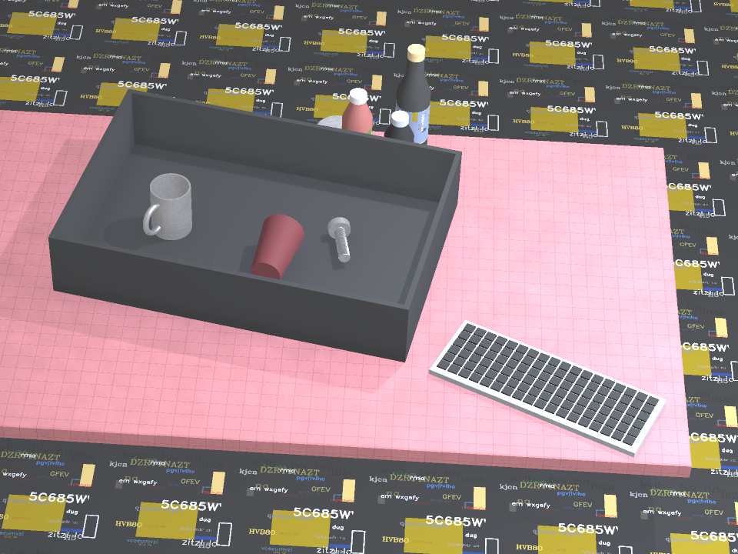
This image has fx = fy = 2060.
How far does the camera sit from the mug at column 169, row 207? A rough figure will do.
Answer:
About 3.5 m.
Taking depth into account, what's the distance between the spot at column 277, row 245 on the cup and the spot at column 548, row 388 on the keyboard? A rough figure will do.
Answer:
About 0.5 m.
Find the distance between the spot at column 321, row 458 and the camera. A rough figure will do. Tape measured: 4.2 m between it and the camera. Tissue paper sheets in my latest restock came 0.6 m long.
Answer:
4.2 m.
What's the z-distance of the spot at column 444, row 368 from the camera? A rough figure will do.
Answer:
About 3.3 m.
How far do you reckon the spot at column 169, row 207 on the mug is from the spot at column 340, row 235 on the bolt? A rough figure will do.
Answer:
About 0.3 m.
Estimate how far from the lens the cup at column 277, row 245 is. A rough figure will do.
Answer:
About 3.4 m.
